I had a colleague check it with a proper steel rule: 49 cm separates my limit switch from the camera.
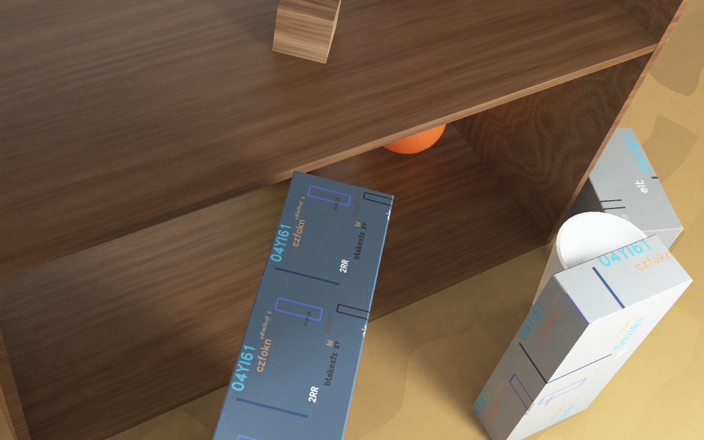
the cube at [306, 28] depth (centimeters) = 56.2
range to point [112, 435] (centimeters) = 66.9
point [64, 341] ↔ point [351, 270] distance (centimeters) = 34.4
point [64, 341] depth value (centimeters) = 70.1
